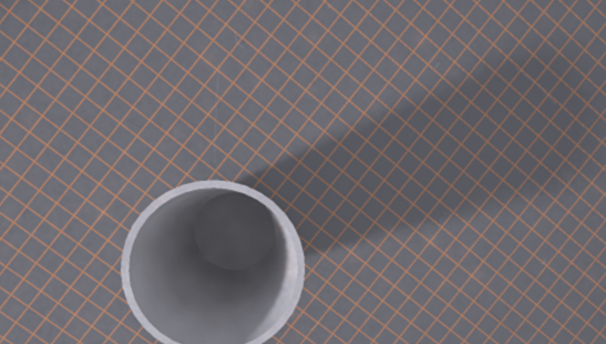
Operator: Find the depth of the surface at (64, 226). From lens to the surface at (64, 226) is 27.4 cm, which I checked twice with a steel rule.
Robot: 27.4 cm.
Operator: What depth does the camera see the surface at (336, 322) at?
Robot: About 28.1 cm.
